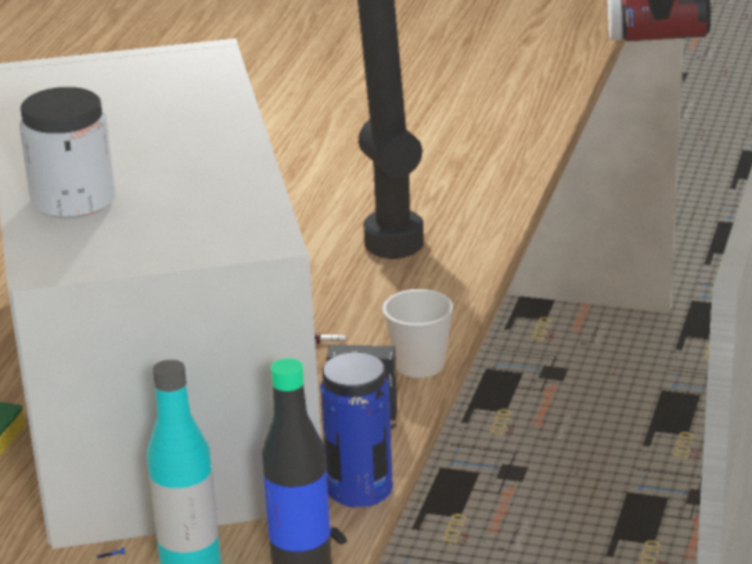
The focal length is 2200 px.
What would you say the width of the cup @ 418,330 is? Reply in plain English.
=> Probably around 0.2 ft.
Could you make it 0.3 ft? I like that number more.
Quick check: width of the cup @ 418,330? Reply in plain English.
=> Roughly 0.2 ft.
